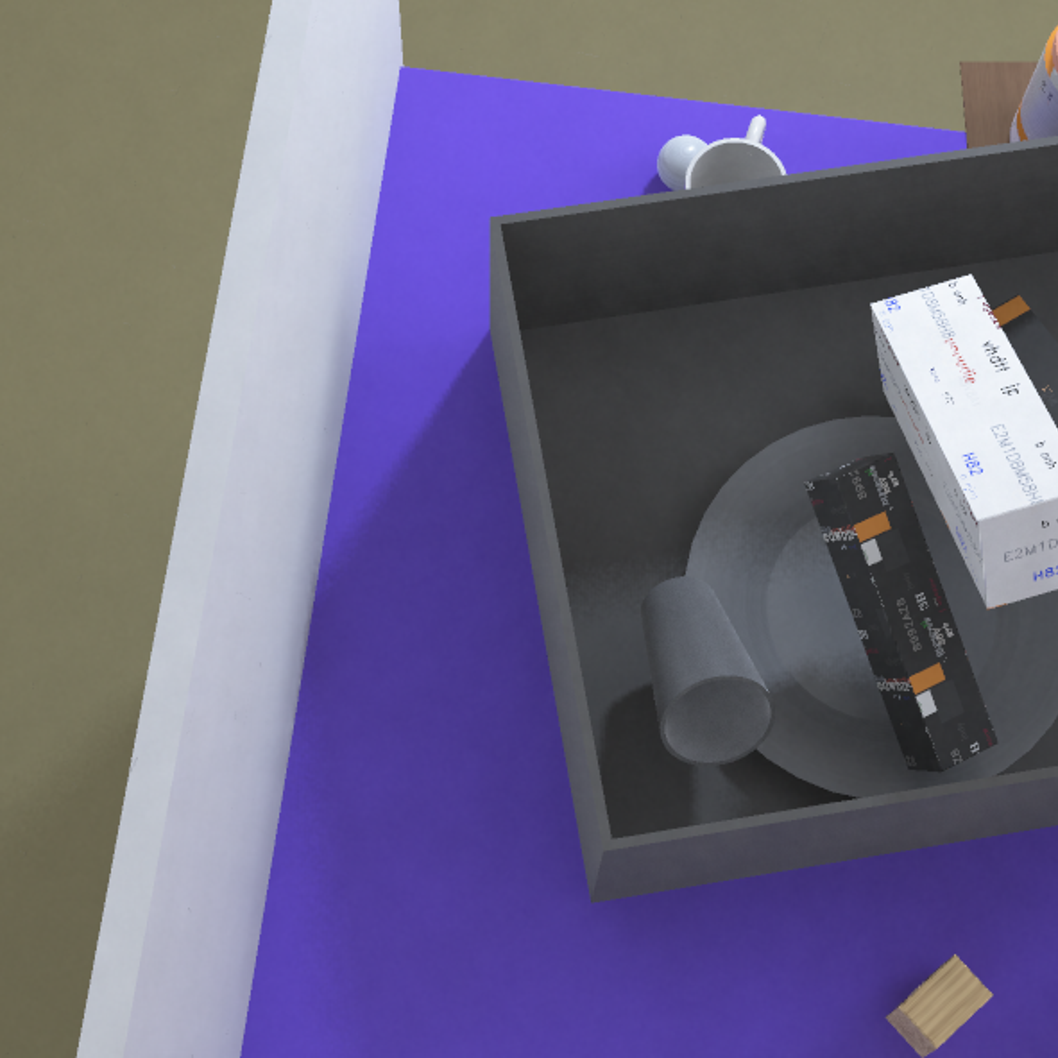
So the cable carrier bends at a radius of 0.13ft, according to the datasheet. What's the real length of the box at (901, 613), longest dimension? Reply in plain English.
About 0.7ft, I think.

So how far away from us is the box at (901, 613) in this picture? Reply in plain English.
4.7ft from the camera.

